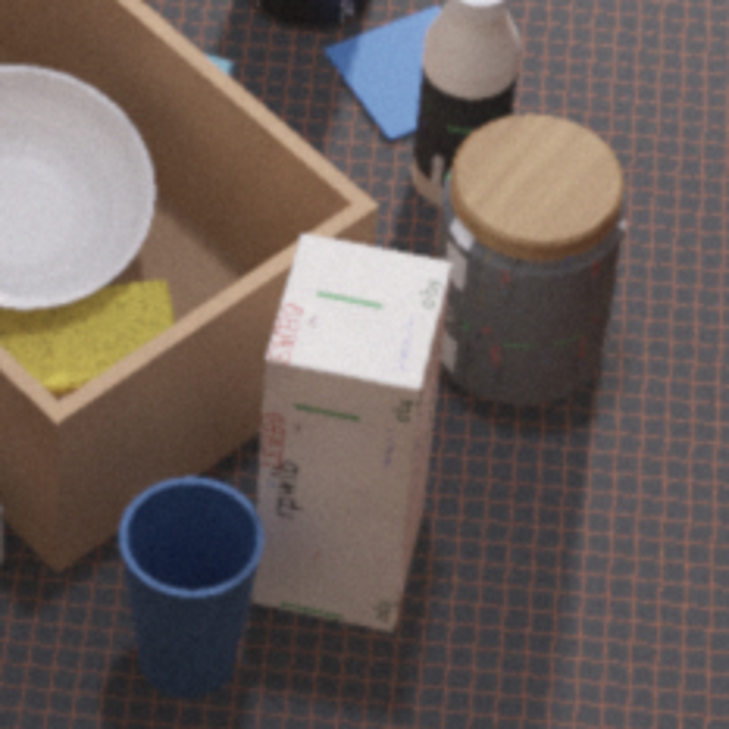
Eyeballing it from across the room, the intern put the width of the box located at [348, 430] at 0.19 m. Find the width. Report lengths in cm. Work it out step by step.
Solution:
Distance ≈ 178.8 cm
Edges: (262, 423), (430, 442)
Apparent span = √((430 - 262)² + (442 - 423)²) = 169 px
Focal length ≈ 3980 px
Physical span = distance · apparent span / focal length = 178.8 · 169 / 3980 = 7.6 cm
